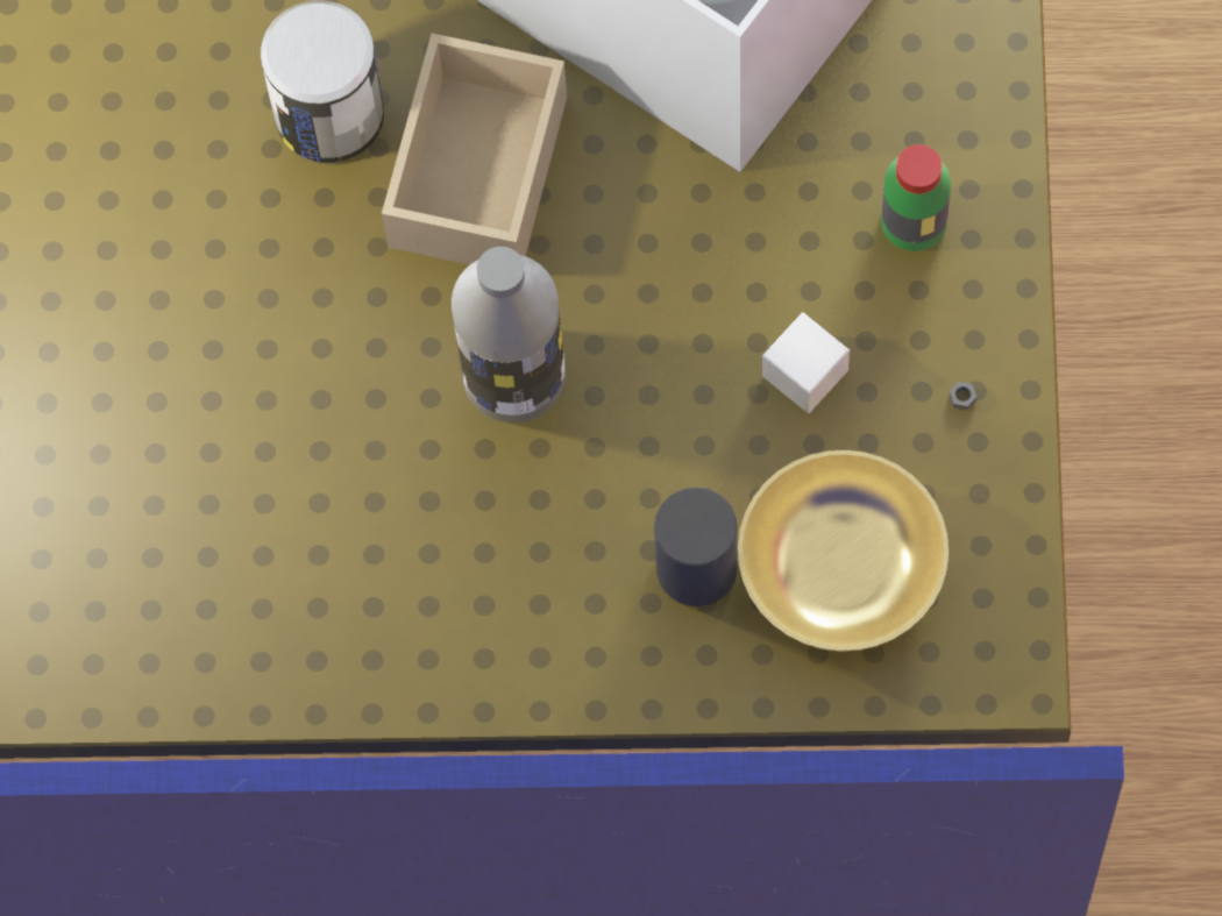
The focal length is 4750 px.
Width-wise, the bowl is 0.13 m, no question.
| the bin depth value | 3.13 m. |
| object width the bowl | 0.13 m. |
